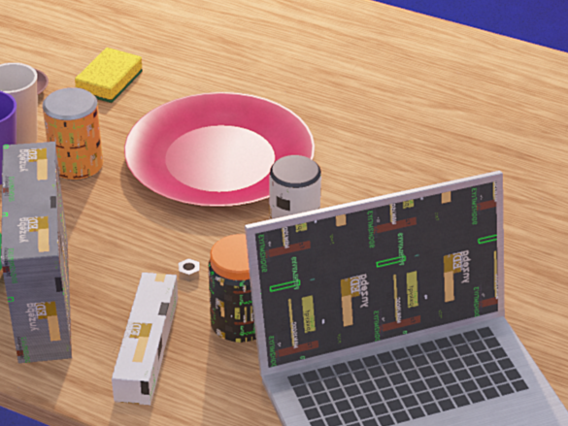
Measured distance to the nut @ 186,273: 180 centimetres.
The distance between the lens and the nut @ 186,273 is 180 centimetres.
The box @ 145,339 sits 167 centimetres from the camera.
